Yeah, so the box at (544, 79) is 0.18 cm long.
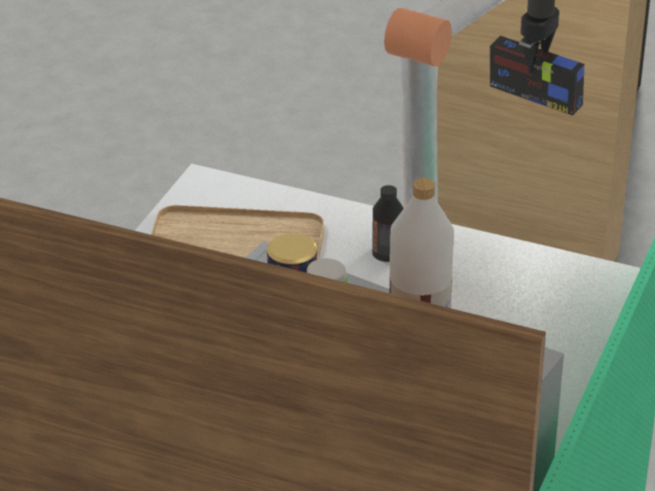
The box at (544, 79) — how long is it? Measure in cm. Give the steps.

0.18 cm can't be right, so I'll go by the picture.
Distance ≈ 343.7 cm
Opposite edges: (490, 60), (582, 91)
Apparent span = √((582 − 490)² + (91 − 60)²) = 97 px
Focal length ≈ 1890 px
Actual span = distance × apparent span / focal length = 343.7 × 97 / 1890 = 17.6 cm
